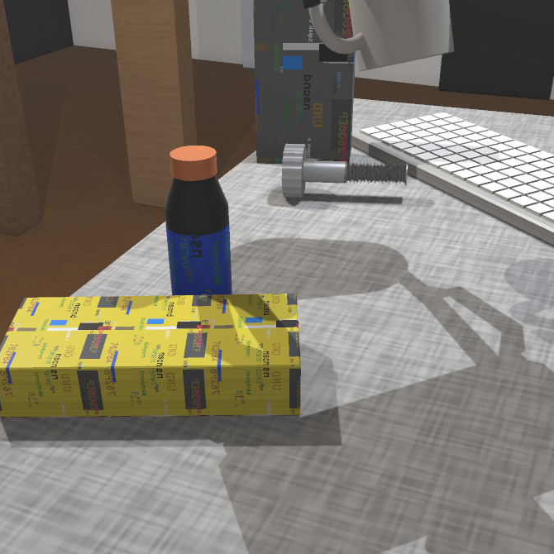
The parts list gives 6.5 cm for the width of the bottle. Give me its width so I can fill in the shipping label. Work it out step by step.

Real size ≈ 6.5 cm (given)
Answer: 6.5 cm
